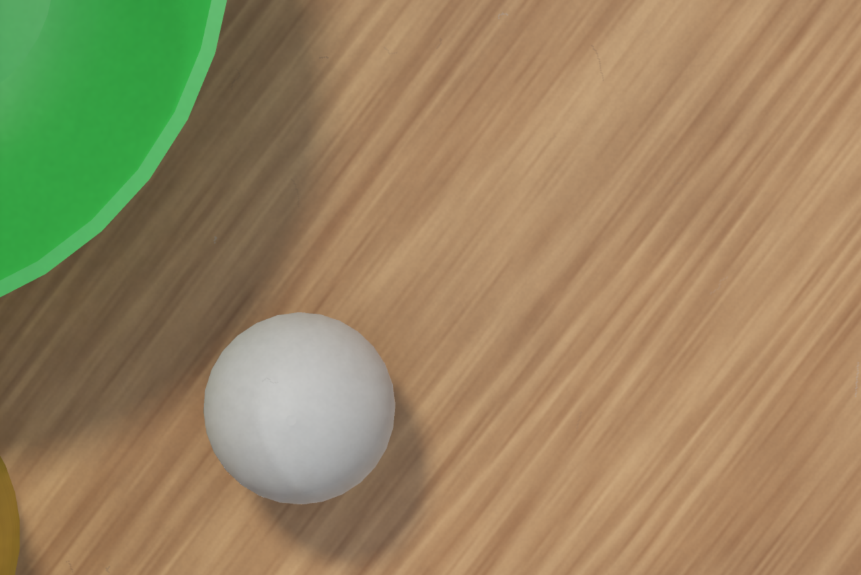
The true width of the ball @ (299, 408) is 4.2 cm.
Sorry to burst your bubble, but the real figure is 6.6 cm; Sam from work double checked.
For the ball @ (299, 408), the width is 6.6 cm.
